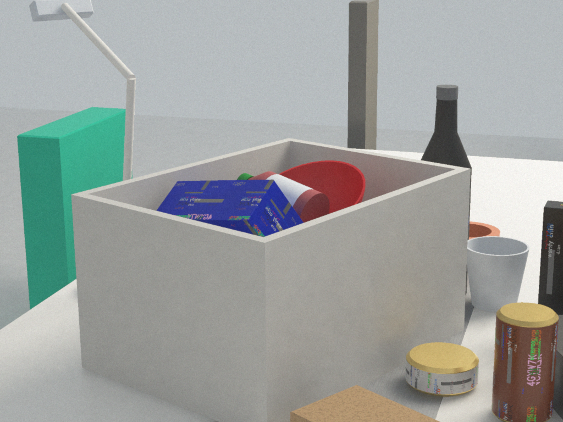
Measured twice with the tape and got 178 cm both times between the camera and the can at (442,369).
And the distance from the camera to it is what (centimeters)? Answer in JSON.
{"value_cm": 178}
